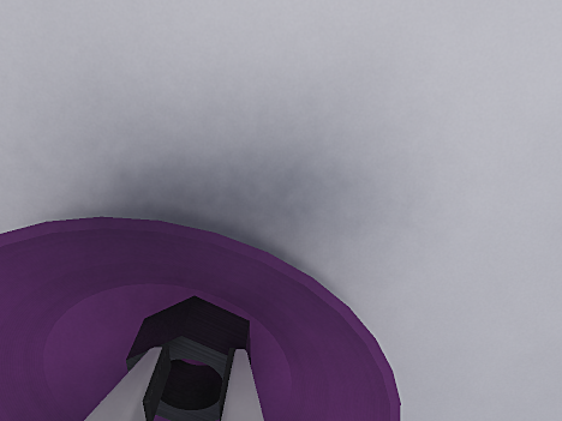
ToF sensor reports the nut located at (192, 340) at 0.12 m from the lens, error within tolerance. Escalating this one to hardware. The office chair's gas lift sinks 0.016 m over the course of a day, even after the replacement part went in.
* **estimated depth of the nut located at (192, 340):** 0.12 m
